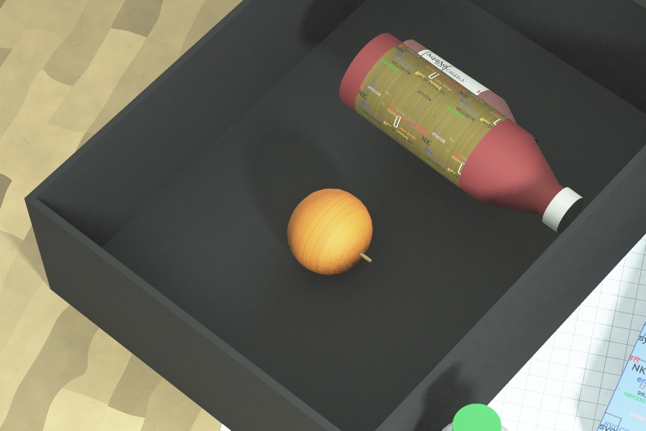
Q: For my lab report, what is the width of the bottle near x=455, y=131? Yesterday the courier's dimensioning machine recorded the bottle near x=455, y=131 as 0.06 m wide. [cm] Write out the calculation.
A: True span = 6.0 cm (as stated)
No estimate is needed, so the answer is 6.0 cm.
